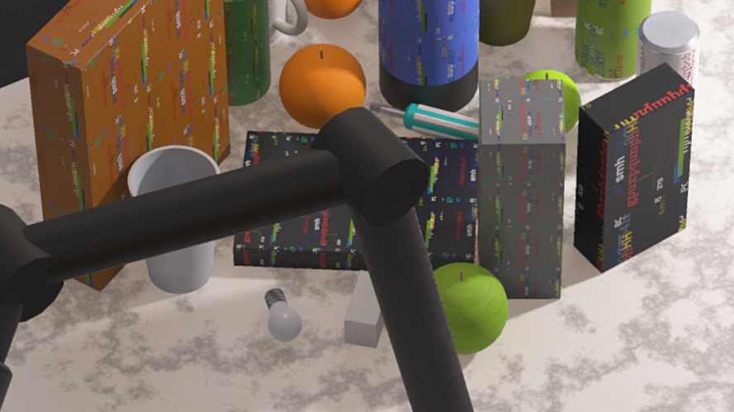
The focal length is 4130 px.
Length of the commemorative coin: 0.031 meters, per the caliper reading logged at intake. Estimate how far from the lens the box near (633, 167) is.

3.43 meters

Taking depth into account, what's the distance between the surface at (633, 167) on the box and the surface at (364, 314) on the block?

0.26 meters

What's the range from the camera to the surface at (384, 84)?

3.64 meters

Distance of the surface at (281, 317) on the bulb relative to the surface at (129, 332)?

0.13 meters

